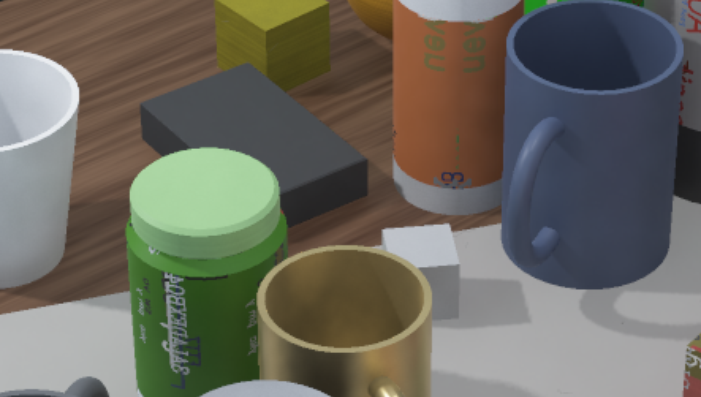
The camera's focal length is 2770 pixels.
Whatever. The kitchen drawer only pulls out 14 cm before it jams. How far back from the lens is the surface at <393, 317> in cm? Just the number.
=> 109.6
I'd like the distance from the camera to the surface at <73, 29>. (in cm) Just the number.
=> 140.6
